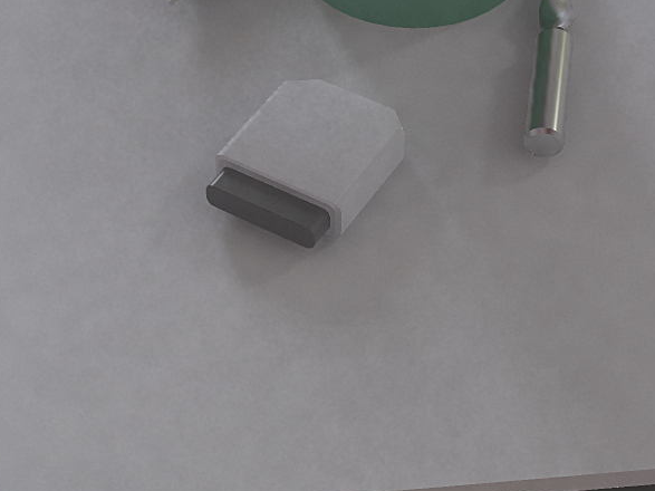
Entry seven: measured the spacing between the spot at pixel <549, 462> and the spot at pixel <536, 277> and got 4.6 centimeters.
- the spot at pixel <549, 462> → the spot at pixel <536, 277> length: 4.6 centimeters
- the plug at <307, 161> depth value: 38.5 centimeters
